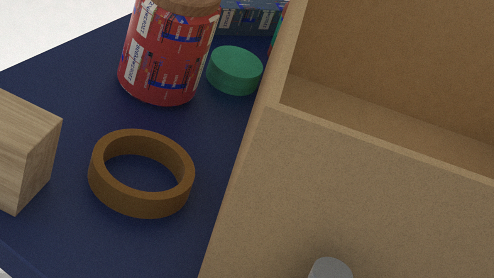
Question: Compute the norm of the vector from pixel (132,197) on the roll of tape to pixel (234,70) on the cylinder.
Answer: about 24.5 cm

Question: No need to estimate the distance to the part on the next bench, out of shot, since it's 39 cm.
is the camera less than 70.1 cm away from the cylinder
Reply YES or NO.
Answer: NO

